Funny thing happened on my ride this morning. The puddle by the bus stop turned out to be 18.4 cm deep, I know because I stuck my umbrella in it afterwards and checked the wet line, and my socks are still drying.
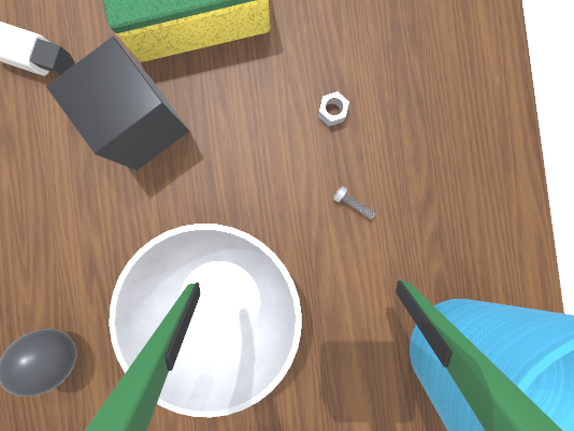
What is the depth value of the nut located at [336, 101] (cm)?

17.9

